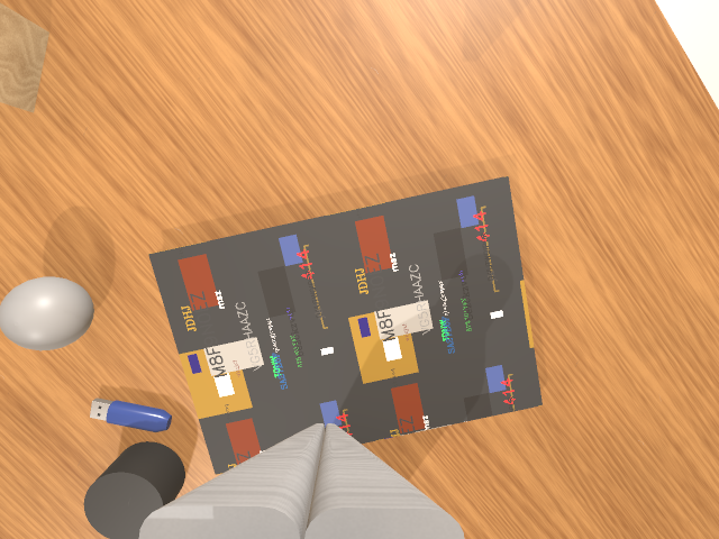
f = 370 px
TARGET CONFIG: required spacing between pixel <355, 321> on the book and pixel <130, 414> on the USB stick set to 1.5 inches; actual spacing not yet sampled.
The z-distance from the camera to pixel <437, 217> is 8.8 inches.
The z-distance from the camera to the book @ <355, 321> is 9.2 inches.
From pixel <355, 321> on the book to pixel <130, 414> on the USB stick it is 6.2 inches.
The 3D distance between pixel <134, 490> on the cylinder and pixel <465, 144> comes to 11.5 inches.
